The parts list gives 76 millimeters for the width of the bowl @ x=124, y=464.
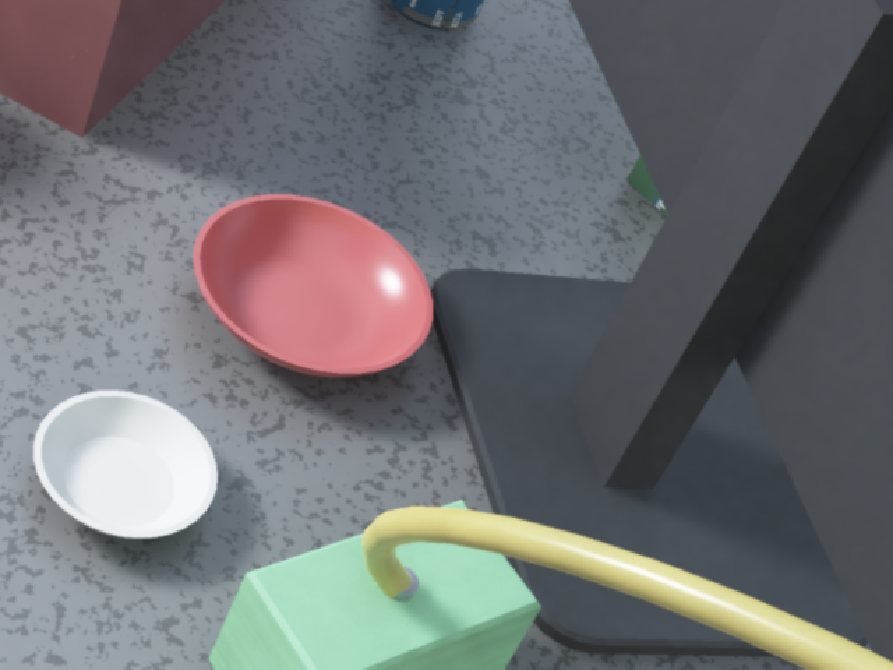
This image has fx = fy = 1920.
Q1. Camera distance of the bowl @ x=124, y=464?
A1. The depth is 805 millimeters.

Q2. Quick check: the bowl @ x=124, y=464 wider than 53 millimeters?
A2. yep

